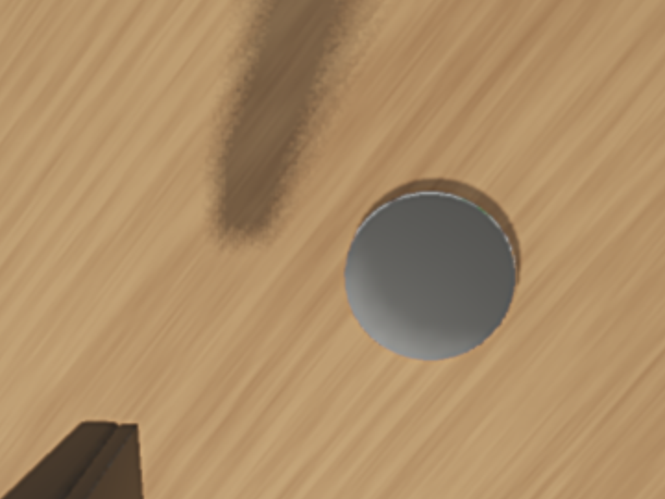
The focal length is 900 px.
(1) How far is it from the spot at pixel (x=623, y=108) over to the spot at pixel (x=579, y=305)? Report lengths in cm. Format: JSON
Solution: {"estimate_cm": 2.8}
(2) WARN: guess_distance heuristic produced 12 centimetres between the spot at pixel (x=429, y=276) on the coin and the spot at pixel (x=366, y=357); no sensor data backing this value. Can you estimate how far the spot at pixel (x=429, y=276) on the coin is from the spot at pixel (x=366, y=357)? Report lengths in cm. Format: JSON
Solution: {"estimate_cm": 1.6}
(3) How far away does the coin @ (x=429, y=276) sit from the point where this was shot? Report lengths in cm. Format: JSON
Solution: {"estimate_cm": 12.4}
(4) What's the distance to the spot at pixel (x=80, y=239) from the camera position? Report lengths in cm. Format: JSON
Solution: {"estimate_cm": 13}
